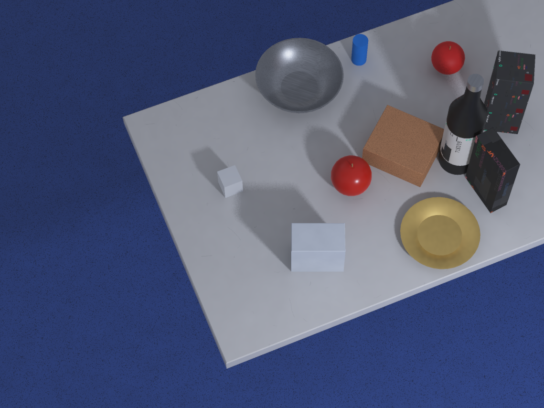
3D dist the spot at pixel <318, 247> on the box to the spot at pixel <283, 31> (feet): 4
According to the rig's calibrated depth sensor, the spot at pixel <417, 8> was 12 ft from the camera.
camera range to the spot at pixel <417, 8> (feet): 12
